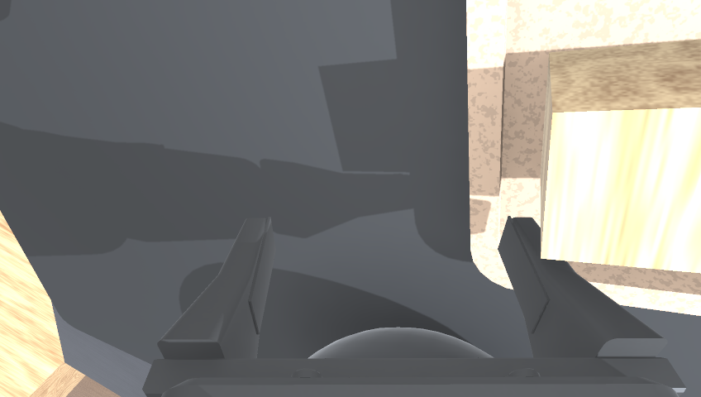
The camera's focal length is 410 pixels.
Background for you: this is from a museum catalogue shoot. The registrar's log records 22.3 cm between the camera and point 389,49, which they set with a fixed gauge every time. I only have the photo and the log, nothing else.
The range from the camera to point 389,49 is 22.3 cm.
